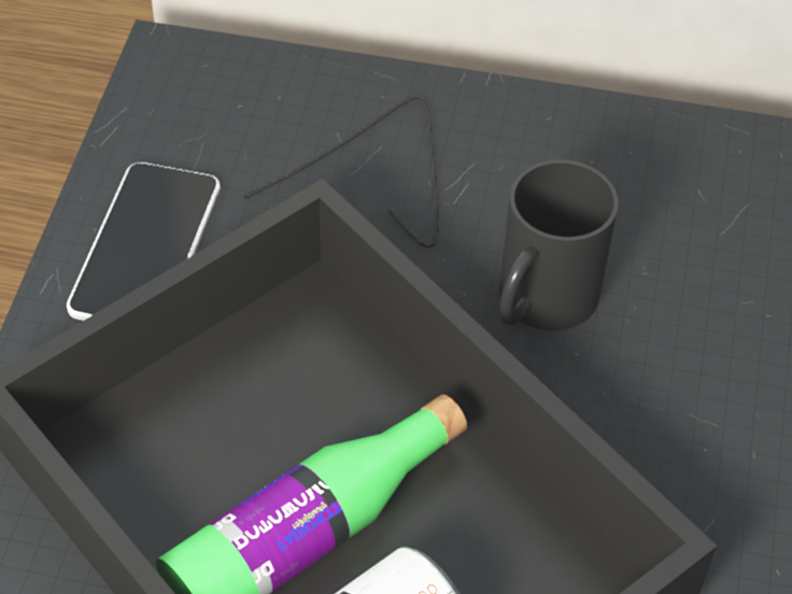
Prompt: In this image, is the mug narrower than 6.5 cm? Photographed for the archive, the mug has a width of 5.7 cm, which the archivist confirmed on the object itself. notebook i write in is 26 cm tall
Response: yes

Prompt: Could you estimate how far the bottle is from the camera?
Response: 82.4 cm

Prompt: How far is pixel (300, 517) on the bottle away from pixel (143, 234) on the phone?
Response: 24.5 cm

